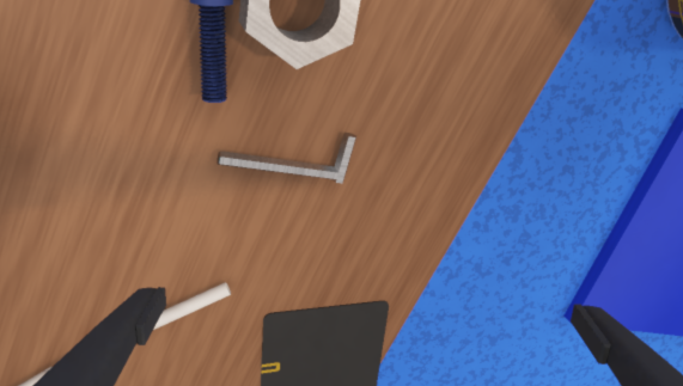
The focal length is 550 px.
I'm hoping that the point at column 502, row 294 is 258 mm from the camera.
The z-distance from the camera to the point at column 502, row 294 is 255 mm.
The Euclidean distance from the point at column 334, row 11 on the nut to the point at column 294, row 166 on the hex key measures 55 mm.
